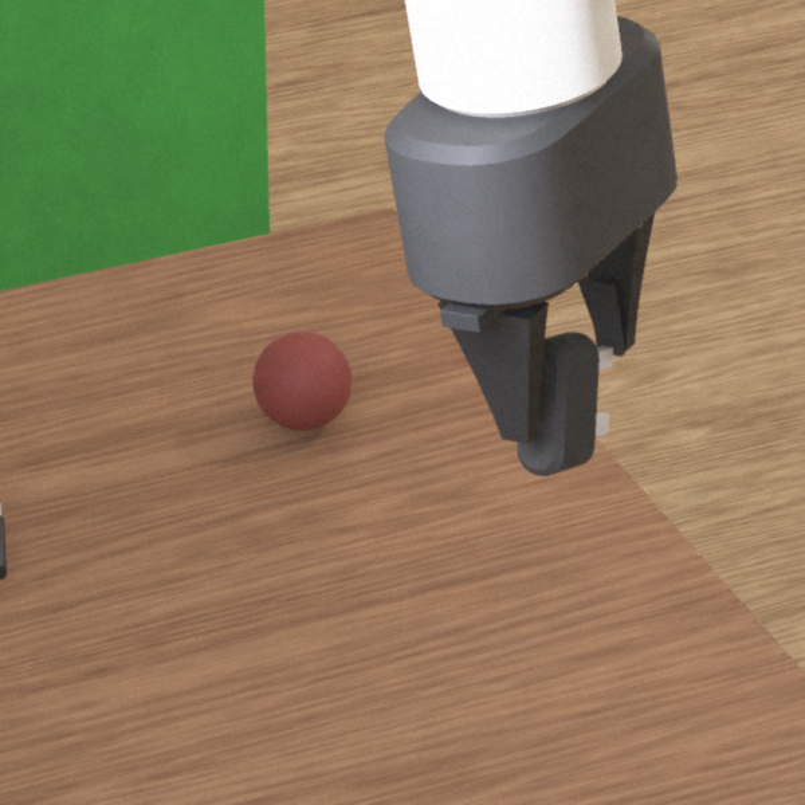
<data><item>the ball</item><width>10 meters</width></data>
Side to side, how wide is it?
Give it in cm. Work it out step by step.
10 meters can't be right, so I'll go by the picture.
Depth ≈ 177.8 cm
Edge pixels: (252, 381), (350, 381)
Size in pixels = 350 - 252 = 98 px
Focal length ≈ 3840 px
Real size = depth × size in pixels / focal length = 177.8 × 98 / 3840 = 4.5 cm
